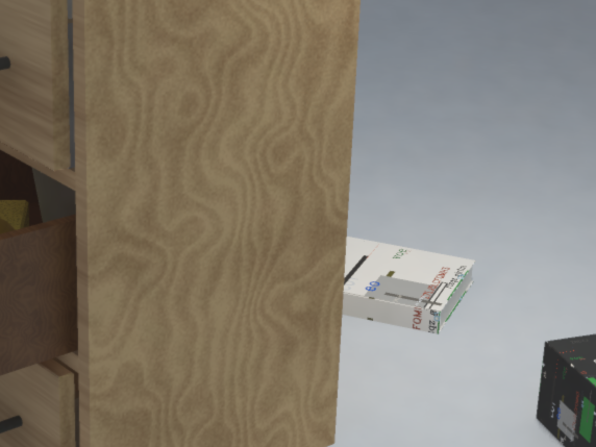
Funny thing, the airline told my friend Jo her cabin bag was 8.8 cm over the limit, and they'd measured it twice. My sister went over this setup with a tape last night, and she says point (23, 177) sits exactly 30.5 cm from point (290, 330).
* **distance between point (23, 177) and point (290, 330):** 30.5 cm
